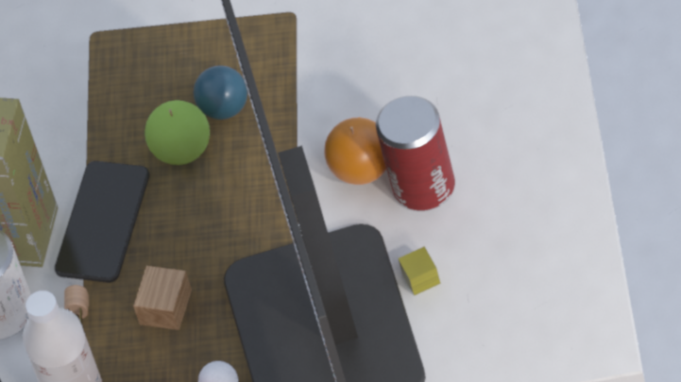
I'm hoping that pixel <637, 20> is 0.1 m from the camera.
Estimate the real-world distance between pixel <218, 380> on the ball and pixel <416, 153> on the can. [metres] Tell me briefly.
Looks like 0.31 m.
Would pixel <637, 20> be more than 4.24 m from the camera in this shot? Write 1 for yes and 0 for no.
1
